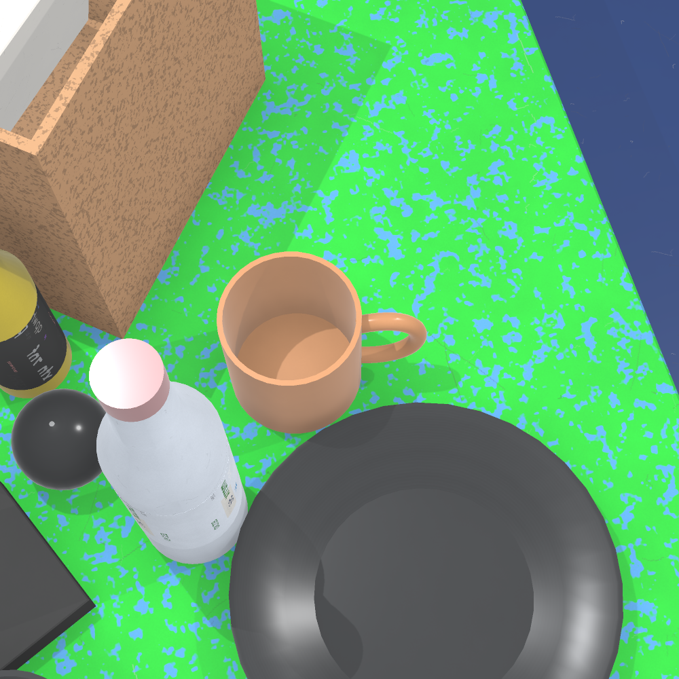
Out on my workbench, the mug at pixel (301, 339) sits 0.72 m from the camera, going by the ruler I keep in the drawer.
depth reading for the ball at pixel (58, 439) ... 0.65 m.
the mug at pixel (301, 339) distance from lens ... 0.72 m.
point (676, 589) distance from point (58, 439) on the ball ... 0.33 m.
